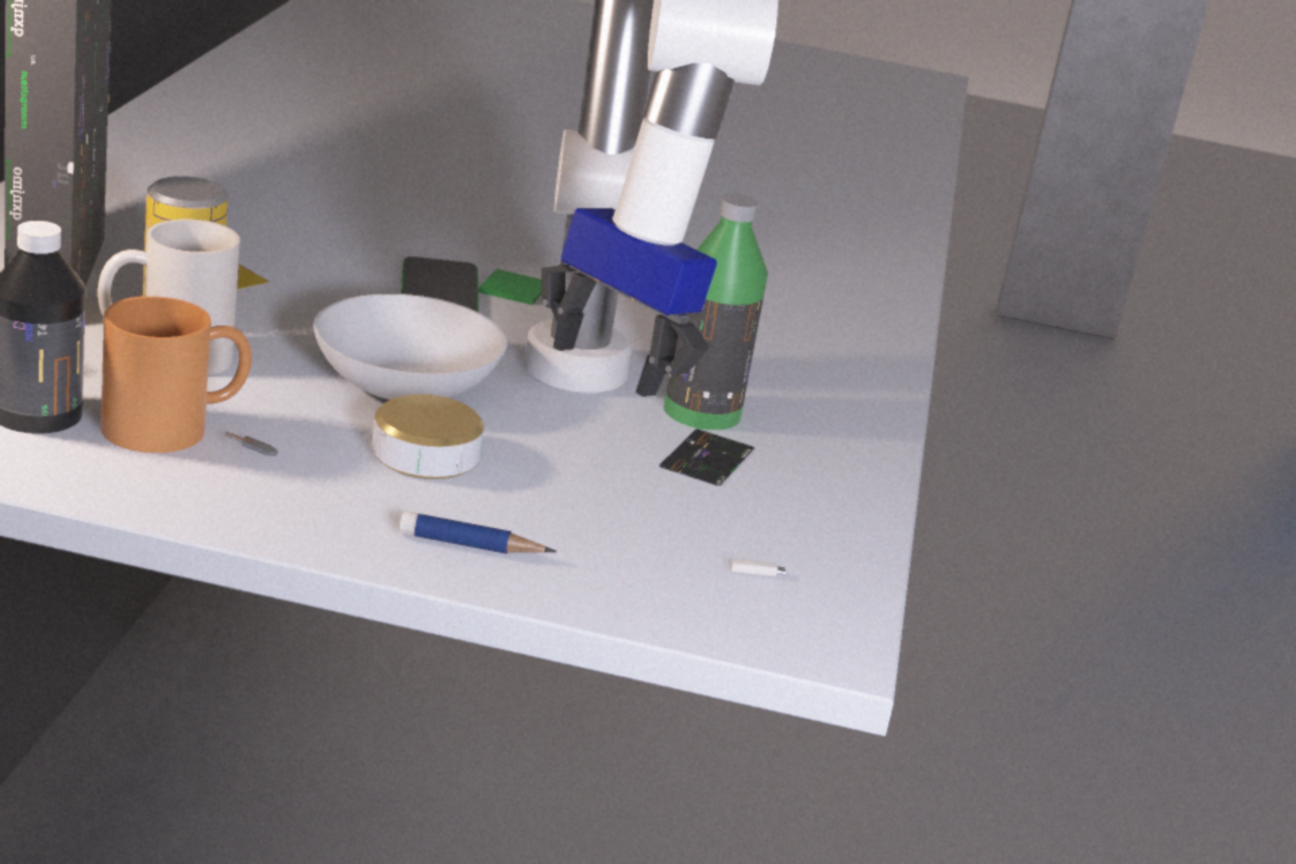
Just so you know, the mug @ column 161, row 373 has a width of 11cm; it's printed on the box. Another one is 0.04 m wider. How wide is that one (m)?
That would be 0.15 m.
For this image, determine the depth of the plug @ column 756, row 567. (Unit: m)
1.39 m from the camera.
